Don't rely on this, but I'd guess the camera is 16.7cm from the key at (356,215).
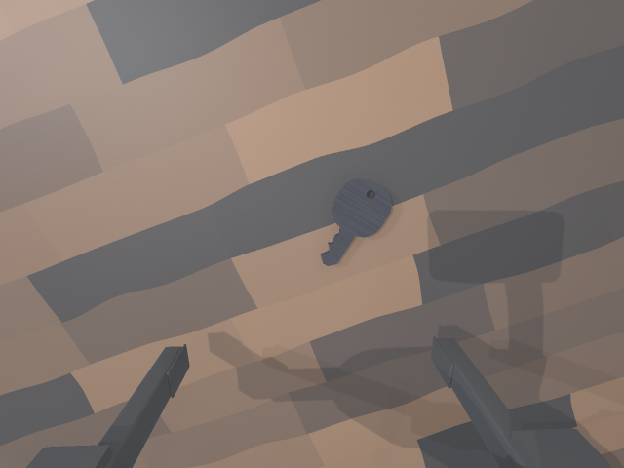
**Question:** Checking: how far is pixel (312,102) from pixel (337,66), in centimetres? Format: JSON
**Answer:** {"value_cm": 1.7}

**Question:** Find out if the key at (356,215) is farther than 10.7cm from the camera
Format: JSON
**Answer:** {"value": true}

